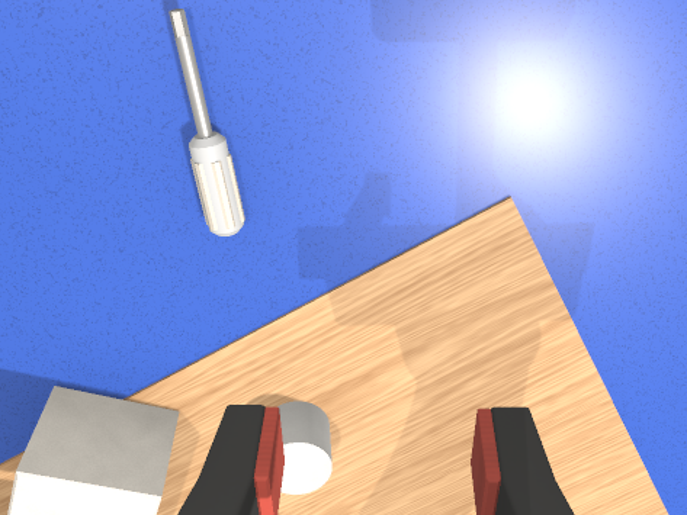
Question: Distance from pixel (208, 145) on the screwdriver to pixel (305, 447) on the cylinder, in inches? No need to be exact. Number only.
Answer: 6

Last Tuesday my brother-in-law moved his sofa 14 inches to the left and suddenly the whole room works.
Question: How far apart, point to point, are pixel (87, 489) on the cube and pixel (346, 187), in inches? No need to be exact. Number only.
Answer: 7

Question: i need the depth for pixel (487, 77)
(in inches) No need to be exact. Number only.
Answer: 13

